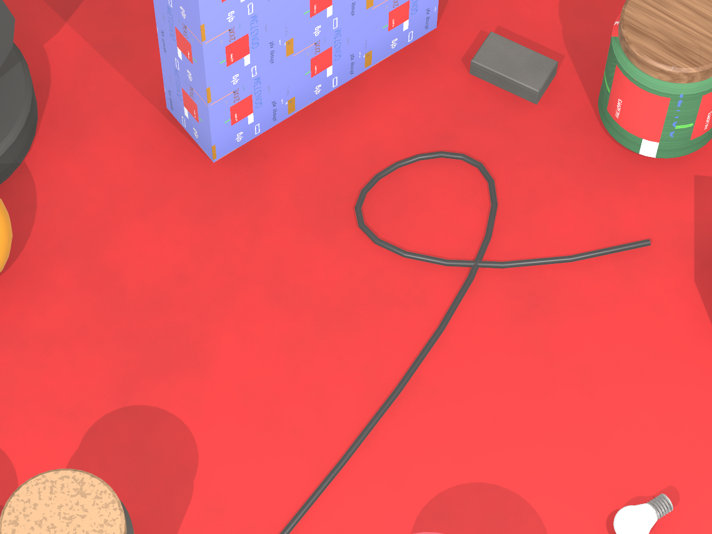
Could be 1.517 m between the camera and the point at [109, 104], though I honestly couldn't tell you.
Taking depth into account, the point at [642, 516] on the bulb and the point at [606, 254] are 0.186 m apart.
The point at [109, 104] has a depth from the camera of 1.284 m.
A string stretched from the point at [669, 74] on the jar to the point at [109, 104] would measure 0.365 m.
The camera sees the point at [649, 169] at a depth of 1.263 m.
